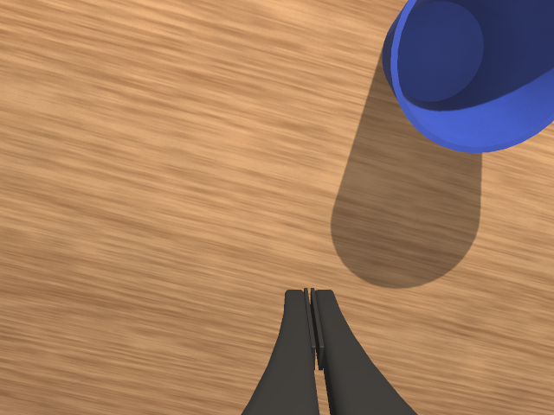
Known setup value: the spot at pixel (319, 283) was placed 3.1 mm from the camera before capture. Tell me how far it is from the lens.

About 327 mm, going by the photo. Is 3.1 mm a typo?

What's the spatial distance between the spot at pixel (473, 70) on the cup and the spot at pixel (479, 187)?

That's roughly 79 mm.

